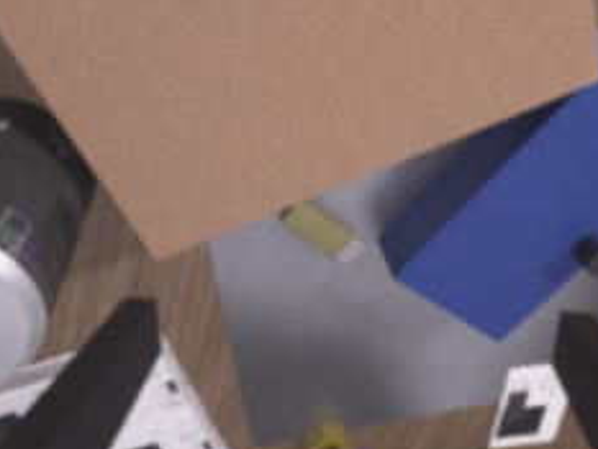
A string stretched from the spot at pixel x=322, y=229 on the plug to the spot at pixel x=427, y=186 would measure 6cm.
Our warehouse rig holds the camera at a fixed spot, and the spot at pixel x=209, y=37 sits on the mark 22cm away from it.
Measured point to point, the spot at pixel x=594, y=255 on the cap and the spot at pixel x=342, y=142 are 15cm apart.
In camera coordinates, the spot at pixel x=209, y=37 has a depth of 22cm.
